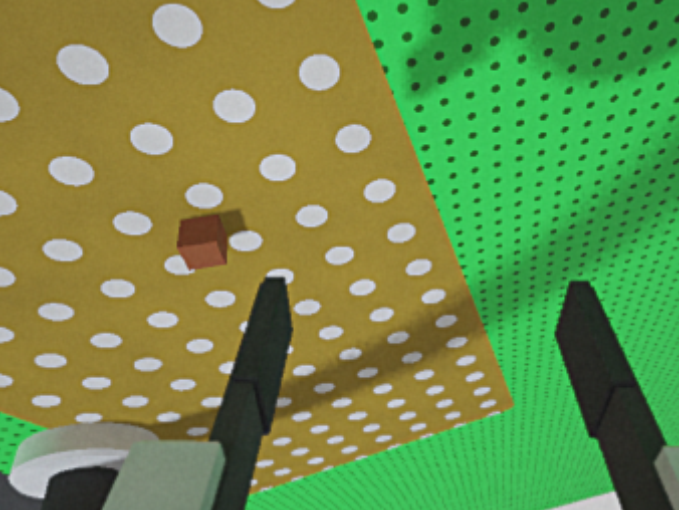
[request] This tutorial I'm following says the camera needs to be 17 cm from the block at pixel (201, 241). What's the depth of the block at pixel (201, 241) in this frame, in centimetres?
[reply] 22 cm
